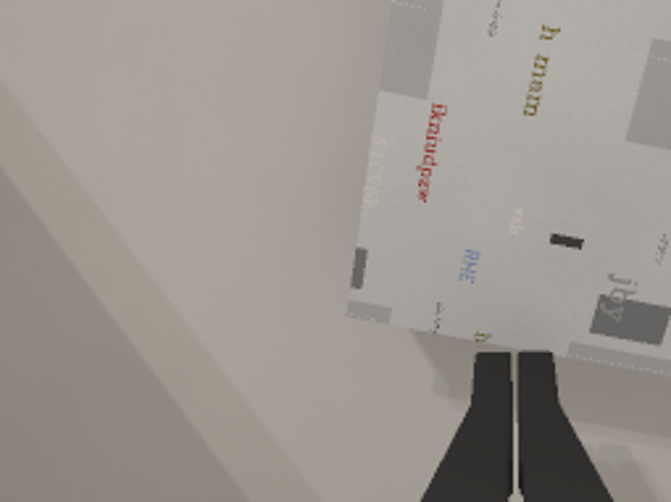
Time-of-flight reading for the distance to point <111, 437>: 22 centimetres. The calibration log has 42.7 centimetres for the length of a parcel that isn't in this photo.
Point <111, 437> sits 22 centimetres from the camera.
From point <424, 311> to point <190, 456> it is 9.6 centimetres.
